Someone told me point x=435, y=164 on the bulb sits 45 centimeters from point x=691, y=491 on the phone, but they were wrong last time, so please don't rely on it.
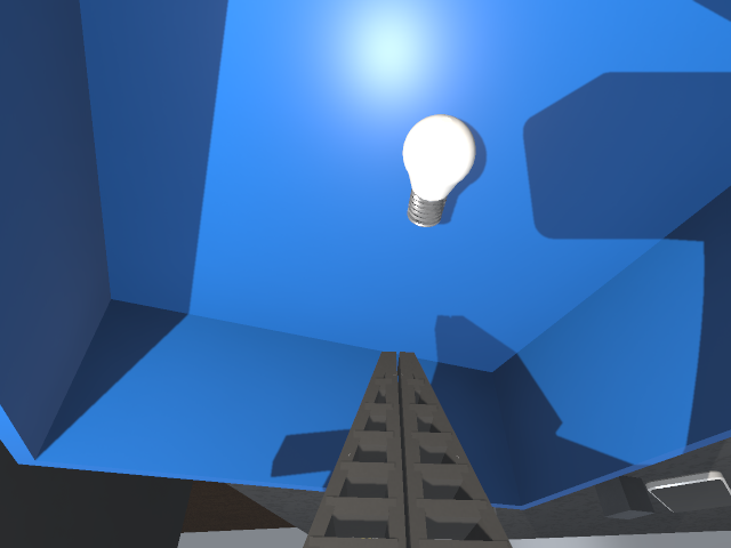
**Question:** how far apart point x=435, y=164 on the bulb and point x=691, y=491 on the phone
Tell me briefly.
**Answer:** 53 centimeters or so.

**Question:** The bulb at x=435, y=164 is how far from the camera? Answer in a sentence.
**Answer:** It's about 12 centimeters away.

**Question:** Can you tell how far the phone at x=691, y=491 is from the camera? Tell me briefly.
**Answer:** Approximately 45 centimeters.

